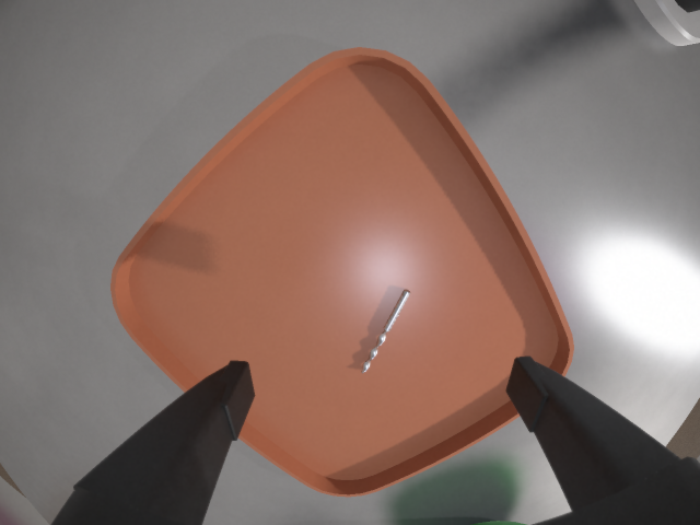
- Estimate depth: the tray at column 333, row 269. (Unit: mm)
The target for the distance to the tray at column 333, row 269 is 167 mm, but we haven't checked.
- Its depth is about 146 mm.
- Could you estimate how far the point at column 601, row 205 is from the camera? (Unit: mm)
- It's roughly 138 mm from the lens.
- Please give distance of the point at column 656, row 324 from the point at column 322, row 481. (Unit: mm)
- About 277 mm, straight-line.
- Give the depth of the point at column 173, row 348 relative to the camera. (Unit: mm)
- It's roughly 160 mm from the lens.
